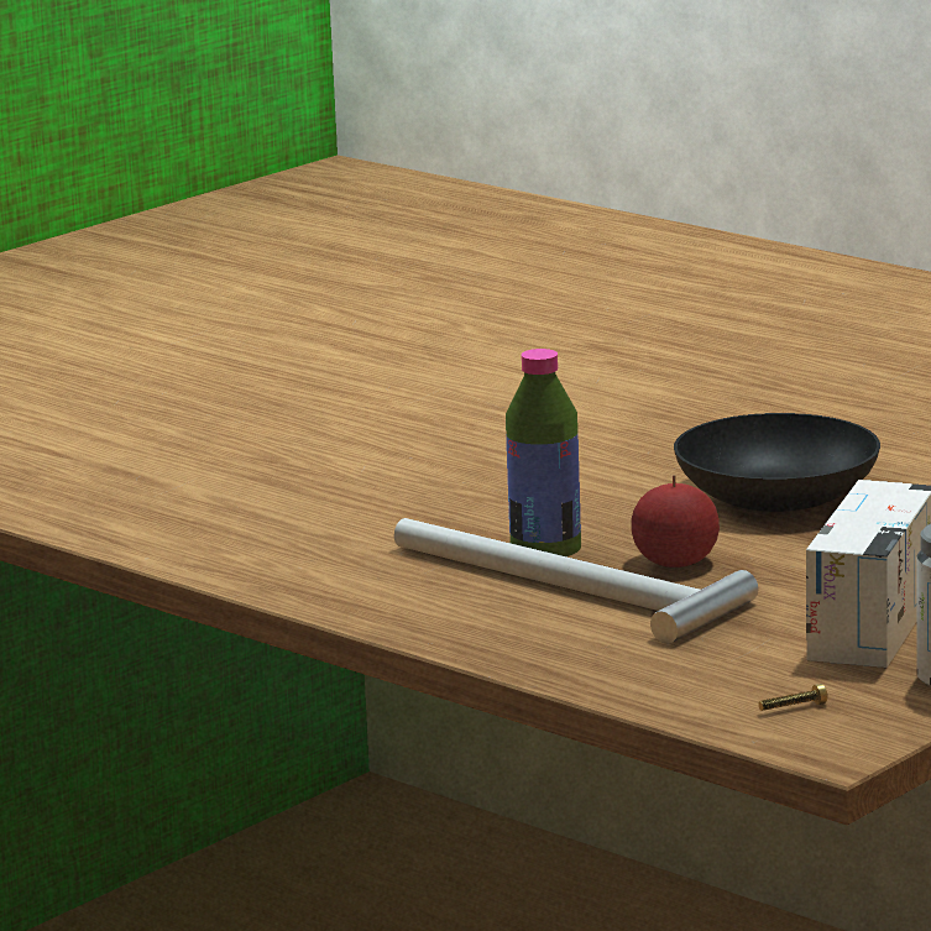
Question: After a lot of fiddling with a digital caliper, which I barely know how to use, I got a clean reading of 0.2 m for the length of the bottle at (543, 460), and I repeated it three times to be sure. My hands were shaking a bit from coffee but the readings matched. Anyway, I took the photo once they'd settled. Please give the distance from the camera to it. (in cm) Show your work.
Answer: Physical size ~ 20.0 cm (as stated)
Endpoints: (539, 349), (545, 551)
Size in the image = sqrt((545 - 539)**2 + (551 - 349)**2) = 202 px
Focal length ~ 3700 px
Depth = focal length * physical size / size in the image = 3700 * 20.0 / 202 = 366.3 cm
